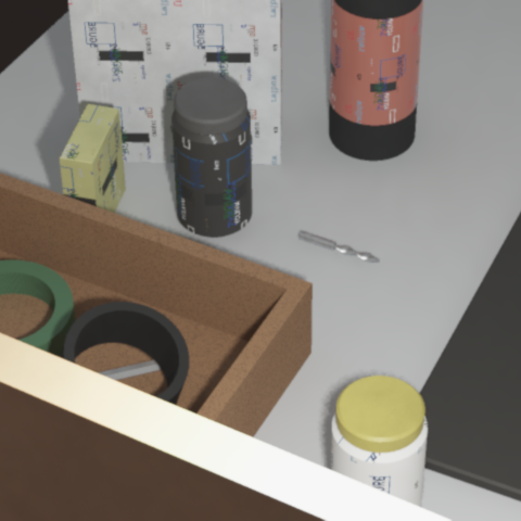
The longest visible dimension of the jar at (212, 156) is 0.13 m.
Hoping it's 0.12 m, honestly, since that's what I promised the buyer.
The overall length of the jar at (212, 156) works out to 0.13 m.
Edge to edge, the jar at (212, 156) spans 0.06 m.
